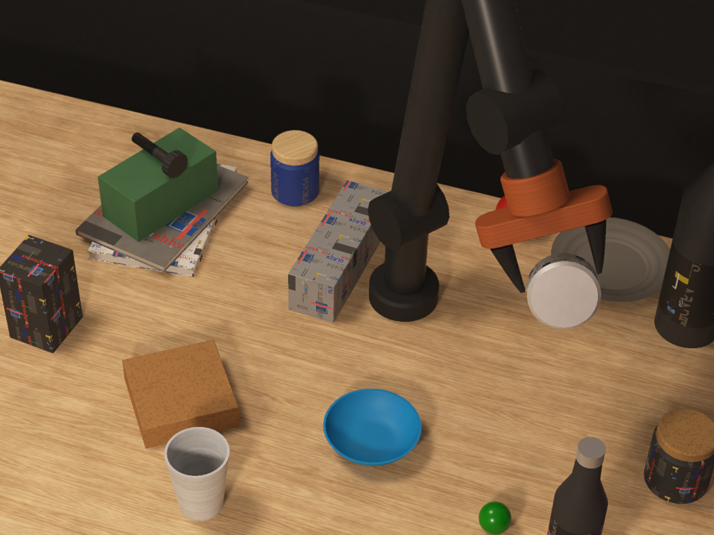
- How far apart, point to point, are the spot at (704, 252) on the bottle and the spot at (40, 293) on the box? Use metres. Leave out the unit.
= 0.85
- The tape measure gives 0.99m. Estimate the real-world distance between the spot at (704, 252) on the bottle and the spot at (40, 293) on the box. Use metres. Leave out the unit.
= 0.99
